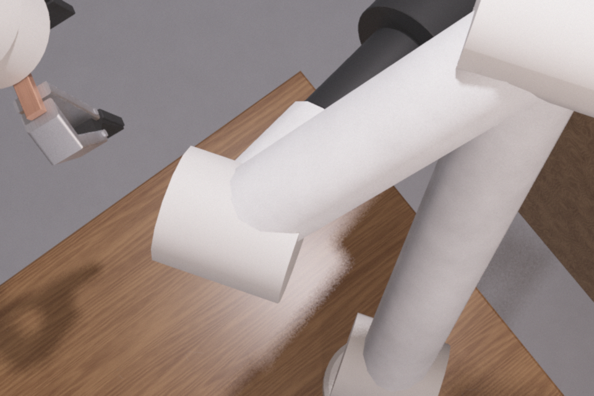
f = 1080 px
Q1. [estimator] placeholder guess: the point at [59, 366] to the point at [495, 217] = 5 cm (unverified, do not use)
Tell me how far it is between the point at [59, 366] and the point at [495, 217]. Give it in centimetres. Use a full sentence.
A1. Taking depth into account, the point at [59, 366] and the point at [495, 217] are 48.9 cm apart.

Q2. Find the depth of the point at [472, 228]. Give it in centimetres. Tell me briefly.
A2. The depth at the point at [472, 228] is 53.4 cm.

